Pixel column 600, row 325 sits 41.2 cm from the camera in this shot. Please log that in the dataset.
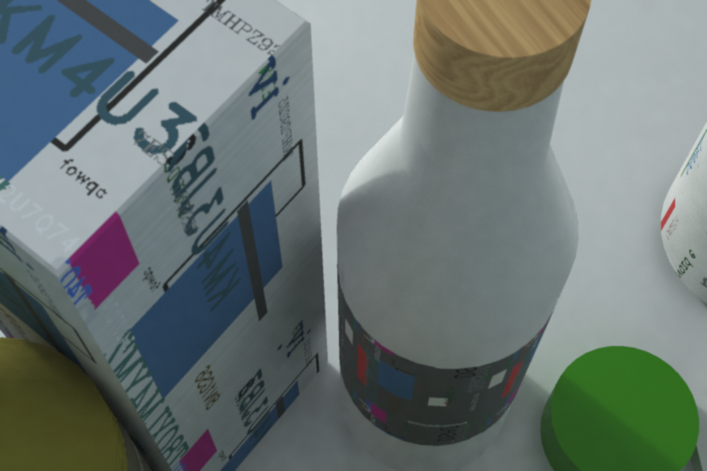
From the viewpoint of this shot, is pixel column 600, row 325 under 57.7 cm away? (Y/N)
Y.
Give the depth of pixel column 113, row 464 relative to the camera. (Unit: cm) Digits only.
26.5
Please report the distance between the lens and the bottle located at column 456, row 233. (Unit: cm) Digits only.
23.9
